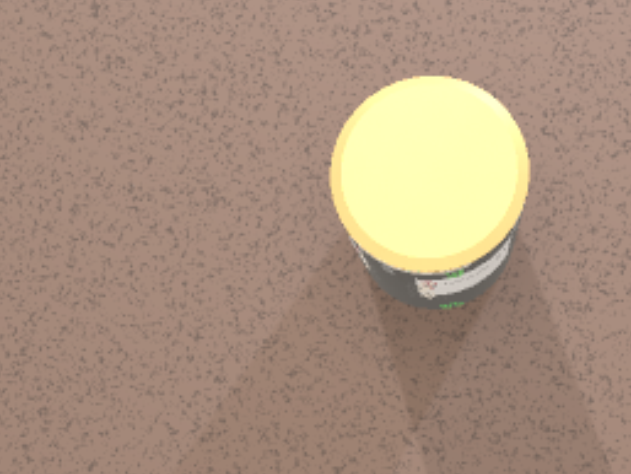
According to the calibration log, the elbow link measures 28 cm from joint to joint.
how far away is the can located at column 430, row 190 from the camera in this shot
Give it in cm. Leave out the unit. 41.8
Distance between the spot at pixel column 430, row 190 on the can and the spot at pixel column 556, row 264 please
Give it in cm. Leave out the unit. 13.2
